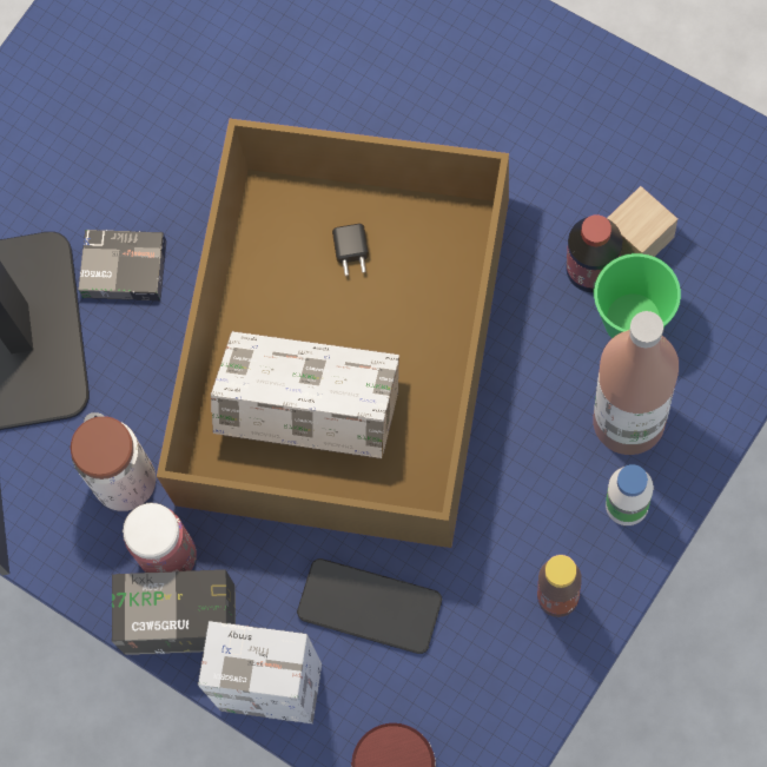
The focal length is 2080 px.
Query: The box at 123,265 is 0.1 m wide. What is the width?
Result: 0.1 m
